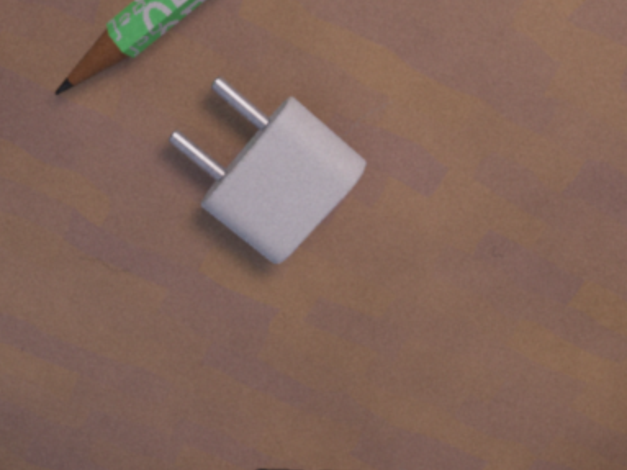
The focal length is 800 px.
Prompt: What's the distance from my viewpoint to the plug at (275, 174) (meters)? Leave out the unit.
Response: 0.22

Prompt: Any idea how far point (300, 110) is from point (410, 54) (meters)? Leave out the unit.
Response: 0.03

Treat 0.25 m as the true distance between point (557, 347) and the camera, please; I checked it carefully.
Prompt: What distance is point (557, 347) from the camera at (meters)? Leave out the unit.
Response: 0.25

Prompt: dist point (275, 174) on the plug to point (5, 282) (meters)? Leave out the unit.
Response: 0.09

